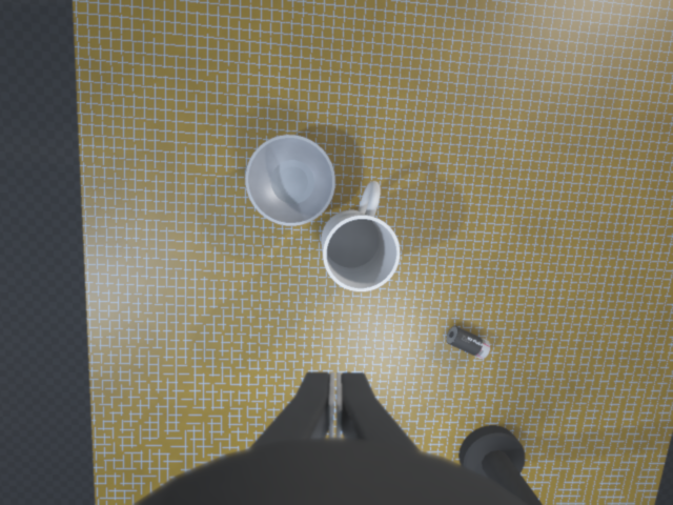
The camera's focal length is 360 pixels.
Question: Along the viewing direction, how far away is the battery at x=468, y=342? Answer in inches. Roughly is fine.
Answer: 18 inches

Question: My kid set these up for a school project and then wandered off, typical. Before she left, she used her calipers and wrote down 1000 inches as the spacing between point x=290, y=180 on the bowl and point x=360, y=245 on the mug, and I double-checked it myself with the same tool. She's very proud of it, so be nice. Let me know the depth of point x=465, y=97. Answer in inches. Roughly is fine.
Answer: 17 inches

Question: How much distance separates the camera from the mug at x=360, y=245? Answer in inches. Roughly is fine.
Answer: 18 inches

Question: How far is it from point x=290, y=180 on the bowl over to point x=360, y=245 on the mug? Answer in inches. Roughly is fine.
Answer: About 5 inches, going by the photo. Is 1000 inches a typo?

